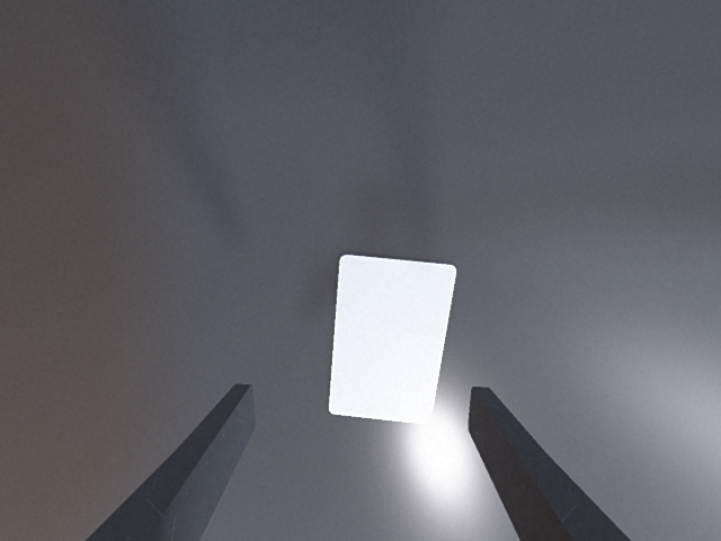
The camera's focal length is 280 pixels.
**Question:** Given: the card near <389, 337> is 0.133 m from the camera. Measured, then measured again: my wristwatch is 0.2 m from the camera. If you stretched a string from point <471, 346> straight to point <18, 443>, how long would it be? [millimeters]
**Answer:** about 255 mm

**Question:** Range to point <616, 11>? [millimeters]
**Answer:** about 102 mm

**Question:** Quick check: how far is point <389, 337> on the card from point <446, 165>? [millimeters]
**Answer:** about 80 mm

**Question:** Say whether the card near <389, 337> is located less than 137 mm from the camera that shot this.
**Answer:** yes

